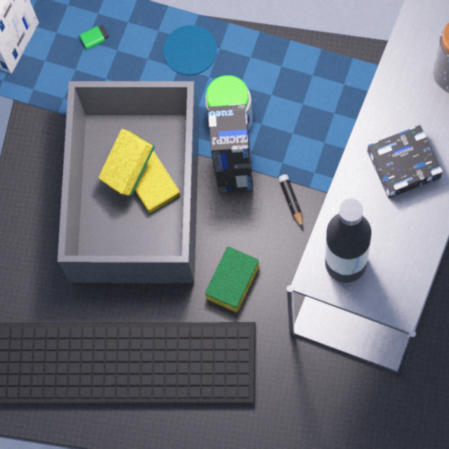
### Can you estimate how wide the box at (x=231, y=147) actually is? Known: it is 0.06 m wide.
0.06 m

